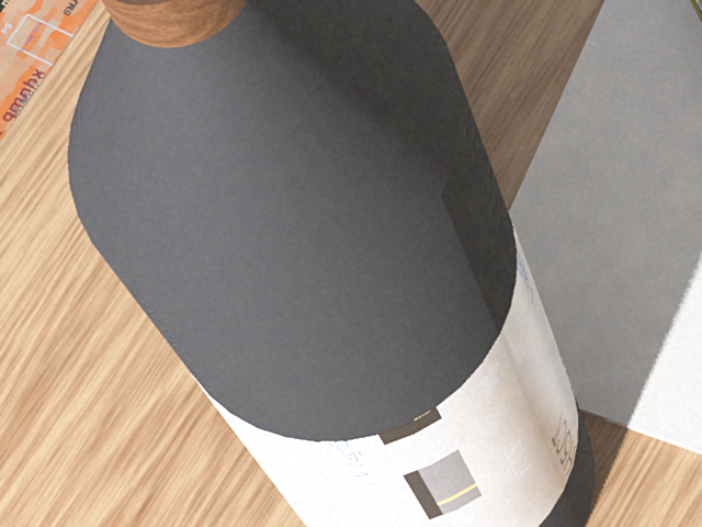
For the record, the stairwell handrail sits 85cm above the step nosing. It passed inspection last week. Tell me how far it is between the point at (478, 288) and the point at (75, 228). 27.7cm.
